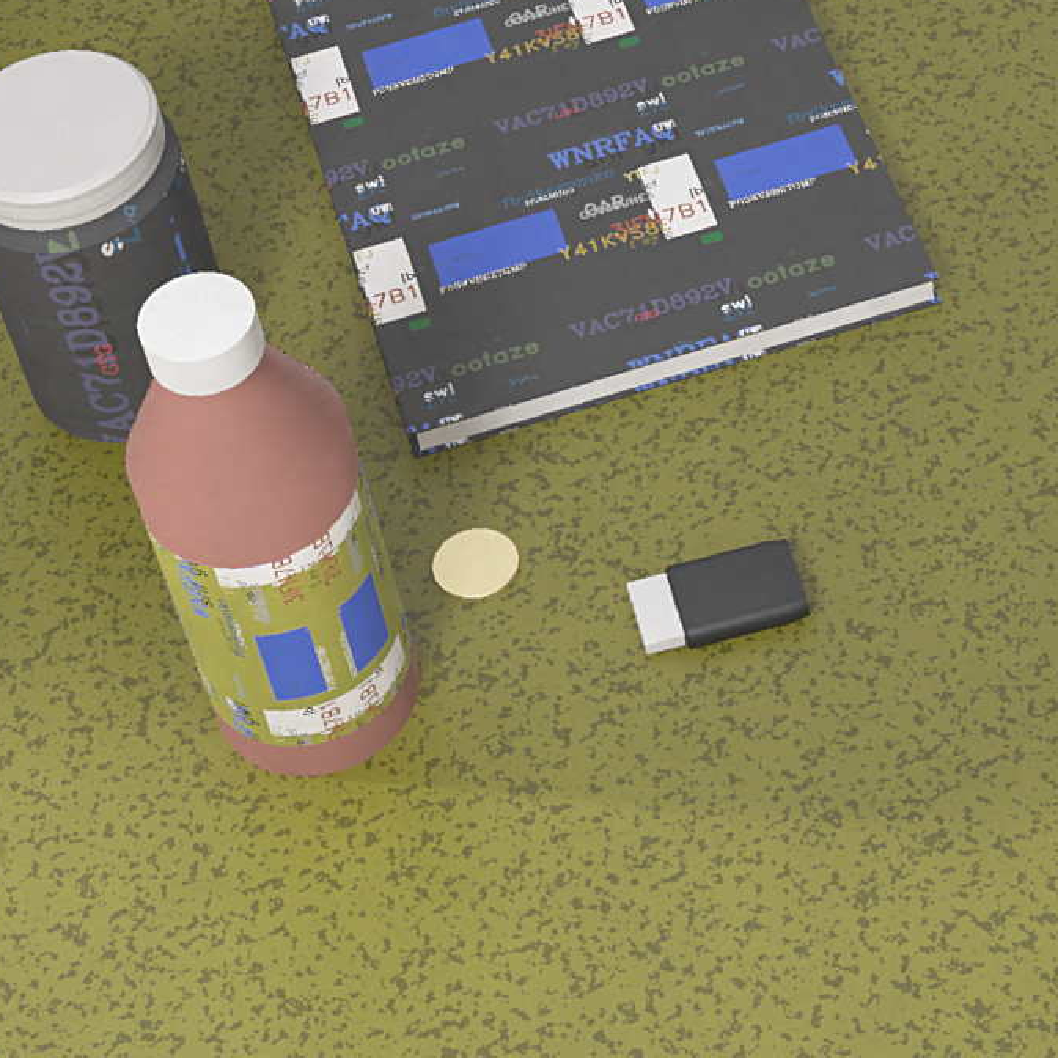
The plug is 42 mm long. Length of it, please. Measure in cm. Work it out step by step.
Physical span ~ 4.2 cm (given)
There's nothing to calculate: the length is 4.2 cm.
